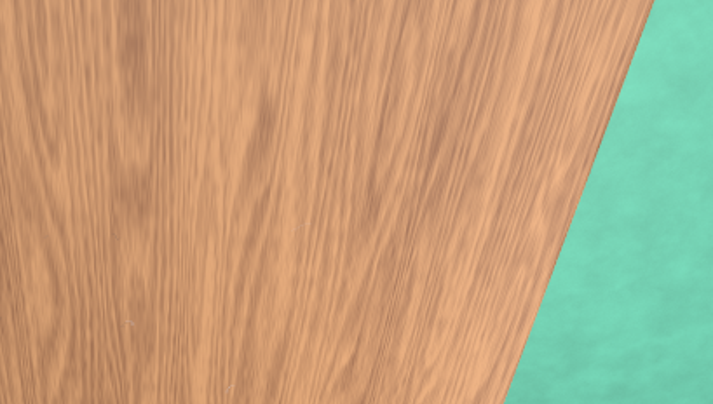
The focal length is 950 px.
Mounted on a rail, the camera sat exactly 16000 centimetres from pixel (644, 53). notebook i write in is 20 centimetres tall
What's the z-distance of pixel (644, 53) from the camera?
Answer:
About 109.2 centimetres, going by the photo. Is 16000 centimetres a typo?
